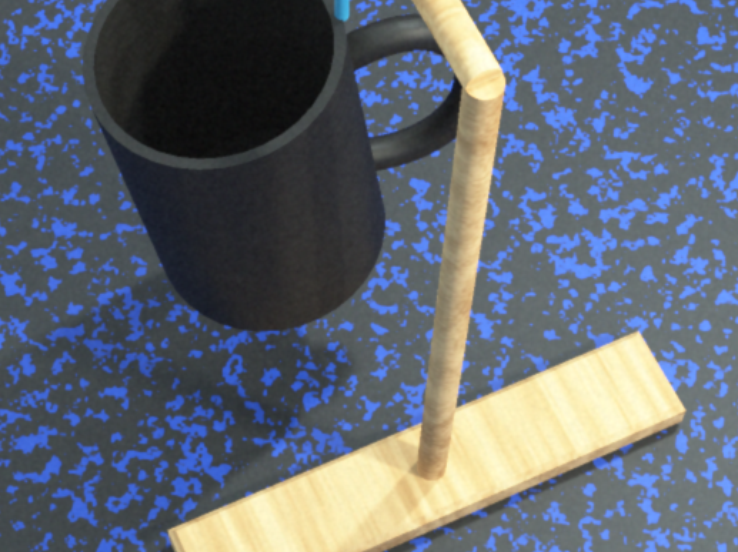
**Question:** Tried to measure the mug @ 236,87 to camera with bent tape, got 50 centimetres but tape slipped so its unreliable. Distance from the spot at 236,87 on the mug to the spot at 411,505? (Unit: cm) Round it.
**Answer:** 14 centimetres

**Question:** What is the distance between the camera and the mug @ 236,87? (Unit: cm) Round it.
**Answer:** 60 centimetres

